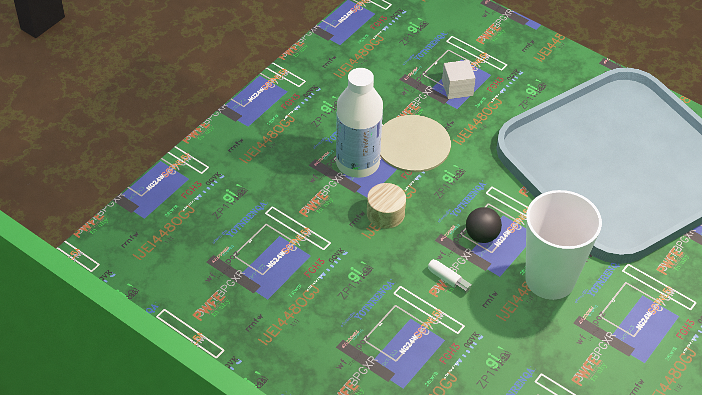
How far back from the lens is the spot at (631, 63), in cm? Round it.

The z-distance from the camera to the spot at (631, 63) is 297 cm.

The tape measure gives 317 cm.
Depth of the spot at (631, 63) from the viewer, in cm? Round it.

Along the camera's viewing axis, the spot at (631, 63) is 317 cm out.

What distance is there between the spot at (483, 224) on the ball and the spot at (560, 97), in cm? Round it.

As the crow flies, the spot at (483, 224) on the ball to the spot at (560, 97) is 27 cm.

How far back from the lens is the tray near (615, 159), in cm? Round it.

The z-distance from the camera to the tray near (615, 159) is 175 cm.

